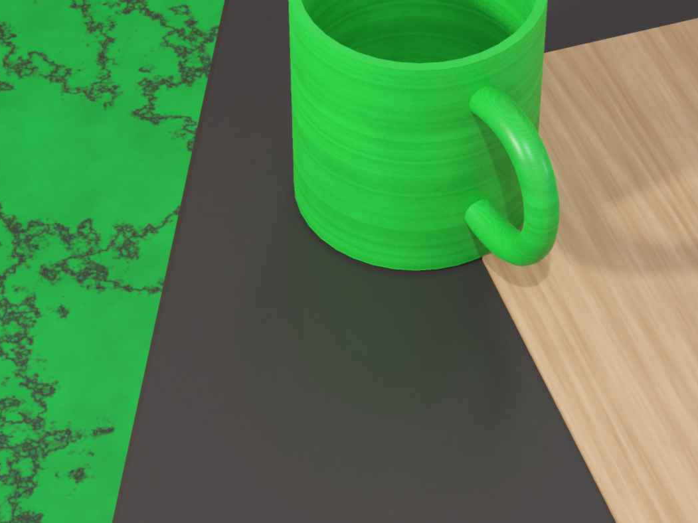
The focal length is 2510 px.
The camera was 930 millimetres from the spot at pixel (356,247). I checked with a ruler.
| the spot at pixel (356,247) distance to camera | 930 millimetres |
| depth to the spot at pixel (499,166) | 906 millimetres |
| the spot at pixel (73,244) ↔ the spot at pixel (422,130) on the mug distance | 1692 millimetres |
